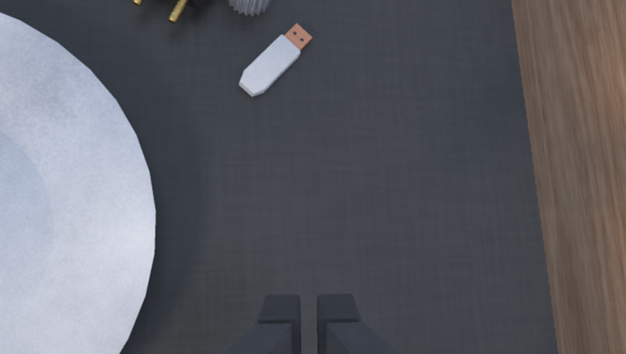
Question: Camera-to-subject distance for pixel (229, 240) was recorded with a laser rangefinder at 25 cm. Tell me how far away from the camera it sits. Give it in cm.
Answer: 25 cm

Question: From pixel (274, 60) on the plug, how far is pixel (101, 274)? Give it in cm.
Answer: 14 cm

